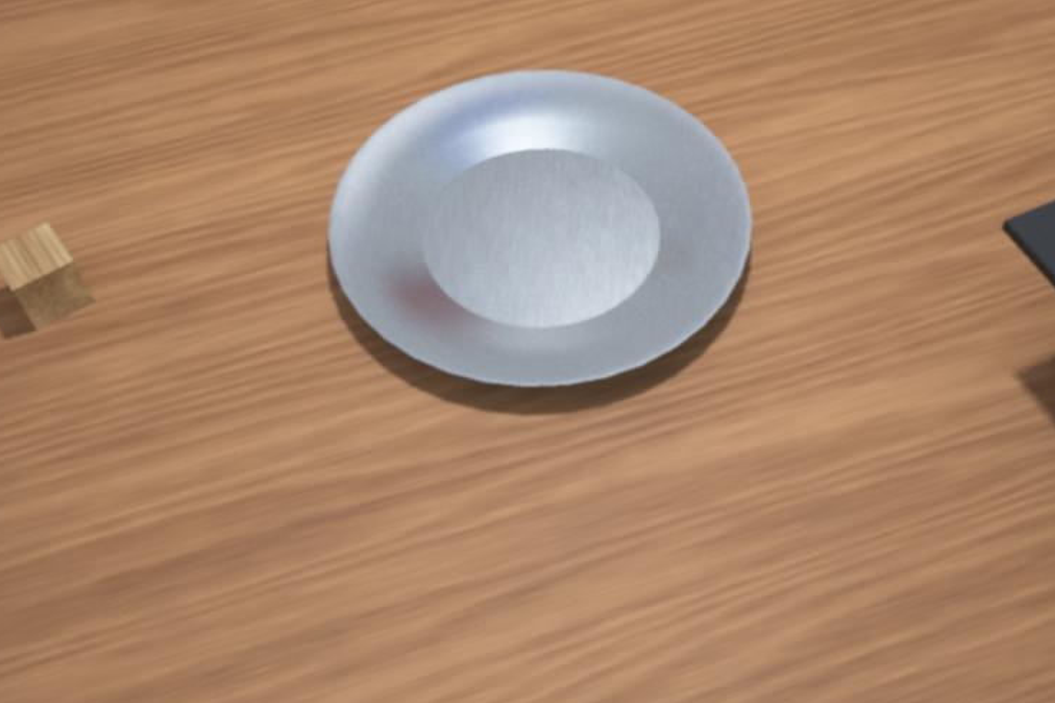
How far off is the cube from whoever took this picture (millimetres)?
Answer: roughly 669 millimetres
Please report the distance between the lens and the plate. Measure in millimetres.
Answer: roughly 727 millimetres
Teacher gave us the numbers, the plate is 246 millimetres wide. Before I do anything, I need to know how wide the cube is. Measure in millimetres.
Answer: roughly 35 millimetres
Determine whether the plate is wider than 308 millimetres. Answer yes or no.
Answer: no
